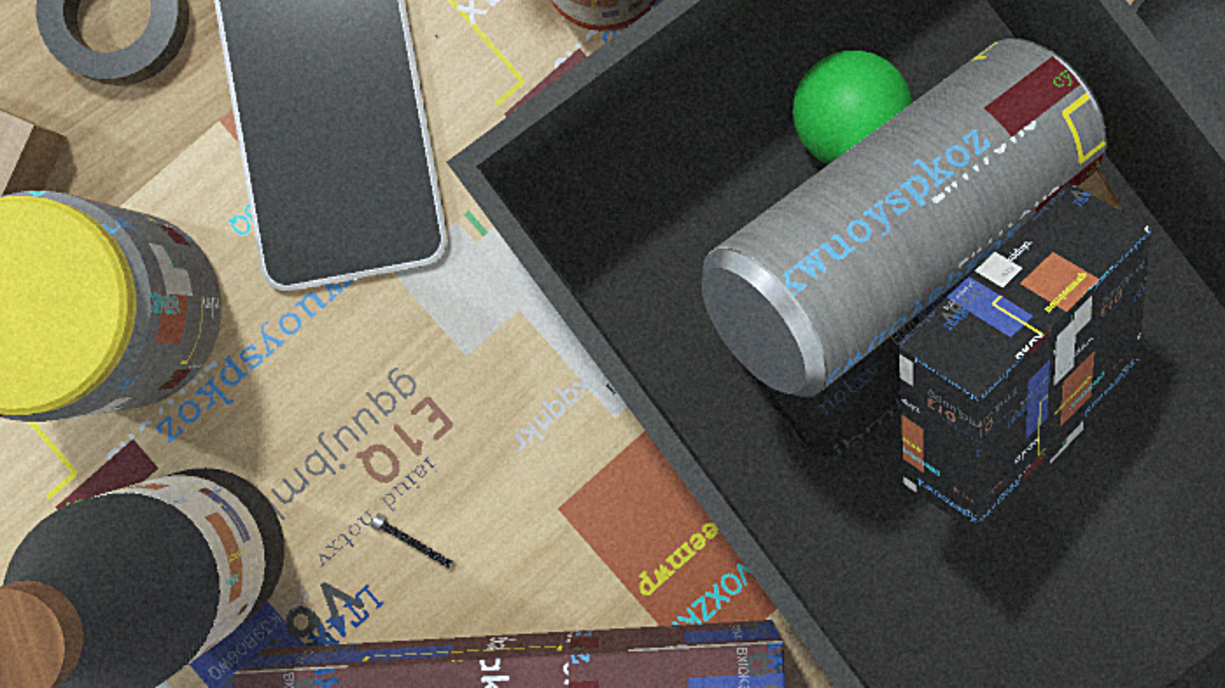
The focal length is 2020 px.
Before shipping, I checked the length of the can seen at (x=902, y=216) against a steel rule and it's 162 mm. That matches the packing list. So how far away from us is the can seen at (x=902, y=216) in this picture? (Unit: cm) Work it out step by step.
True size = 16.2 cm, as given
Opposite edges: (730, 350), (1077, 72)
Size in the image = √((1077 - 730)² + (350 - 72)²) = 445 px
Distance from the camera = focal length · true size / size in the image = 2020 · 16.2 / 445 = 73.5 cm
